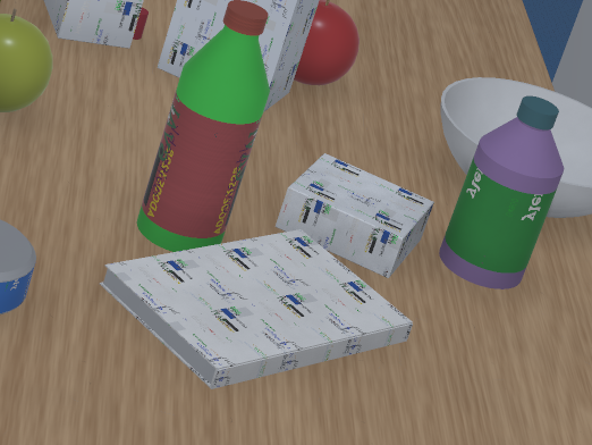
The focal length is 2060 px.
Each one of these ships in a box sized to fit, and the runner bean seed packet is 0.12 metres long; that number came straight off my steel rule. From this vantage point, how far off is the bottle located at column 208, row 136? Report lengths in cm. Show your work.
True span ≈ 19.4 cm
Edge pixels: (172, 251), (250, 2)
Span in the image = √((250 − 172)² + (251 − 2)²) = 261 px
Distance from the camera = focal length × true span ÷ span in the image = 2060 × 19.4 ÷ 261 = 153.1 cm
